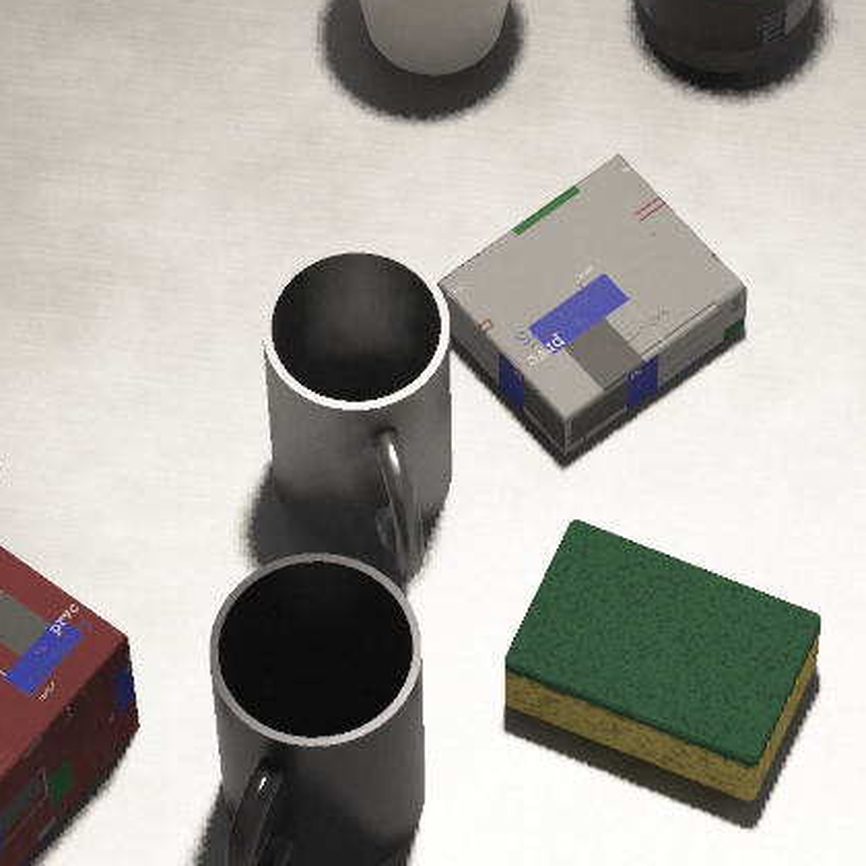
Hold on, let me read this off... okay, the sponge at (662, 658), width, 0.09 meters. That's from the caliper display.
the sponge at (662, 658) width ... 0.09 meters
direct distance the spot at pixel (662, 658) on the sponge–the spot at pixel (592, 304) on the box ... 0.19 meters
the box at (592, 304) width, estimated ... 0.12 meters
